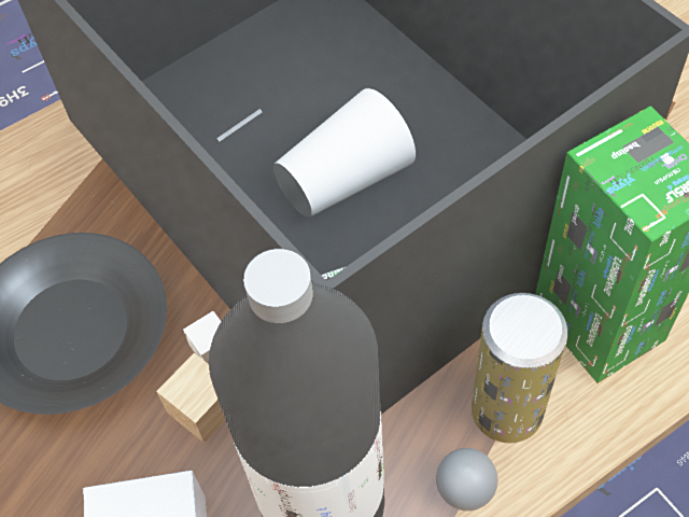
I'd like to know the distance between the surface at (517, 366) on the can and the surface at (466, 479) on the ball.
10.1cm.
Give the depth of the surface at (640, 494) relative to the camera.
149.2cm.
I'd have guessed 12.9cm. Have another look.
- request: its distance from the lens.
149.2cm.
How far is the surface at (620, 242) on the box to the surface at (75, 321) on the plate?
42.7cm.
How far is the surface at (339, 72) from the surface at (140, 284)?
27.6cm.
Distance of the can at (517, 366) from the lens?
63cm.
